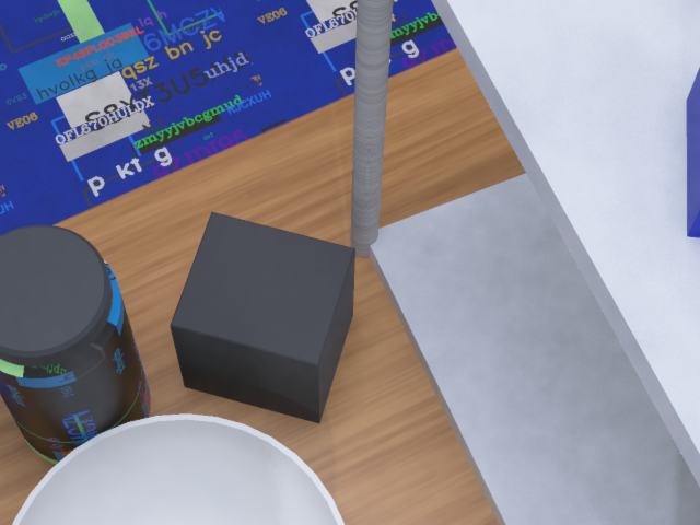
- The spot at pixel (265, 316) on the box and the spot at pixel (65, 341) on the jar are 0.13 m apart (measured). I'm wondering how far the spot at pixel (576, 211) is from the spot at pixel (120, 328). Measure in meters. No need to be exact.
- 0.29 m.
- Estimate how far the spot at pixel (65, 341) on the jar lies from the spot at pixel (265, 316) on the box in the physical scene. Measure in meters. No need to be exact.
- 0.13 m.
